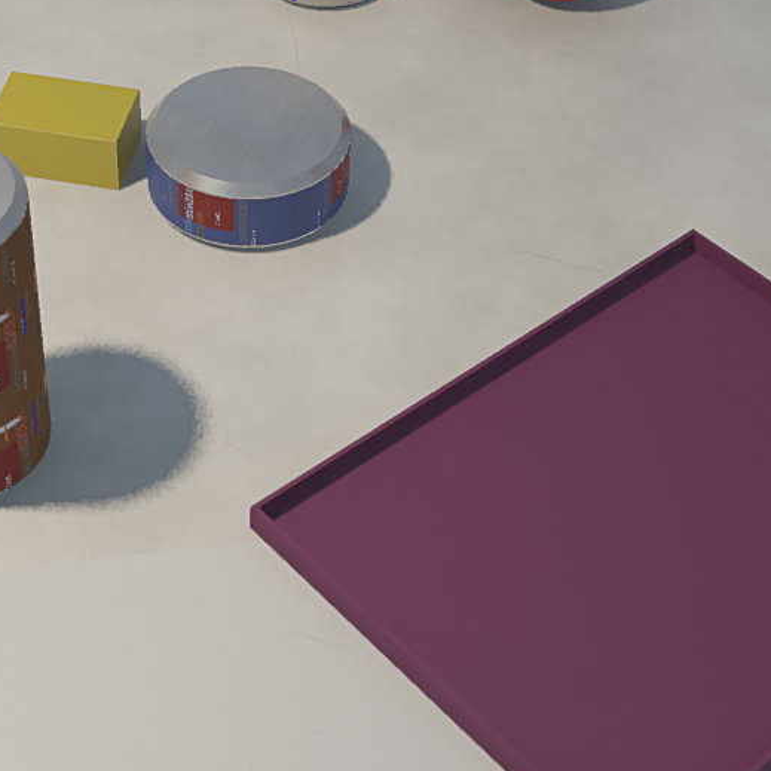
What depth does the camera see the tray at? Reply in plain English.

The camera is separated from the tray by 66 cm.

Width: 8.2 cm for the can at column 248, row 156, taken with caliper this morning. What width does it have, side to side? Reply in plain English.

The true width of the can at column 248, row 156 is 8.2 cm.

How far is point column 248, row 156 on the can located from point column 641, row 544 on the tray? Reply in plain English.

Straight-line distance, point column 248, row 156 on the can to point column 641, row 544 on the tray: 22.2 cm.

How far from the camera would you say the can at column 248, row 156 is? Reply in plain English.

The depth at the can at column 248, row 156 is 76.7 cm.

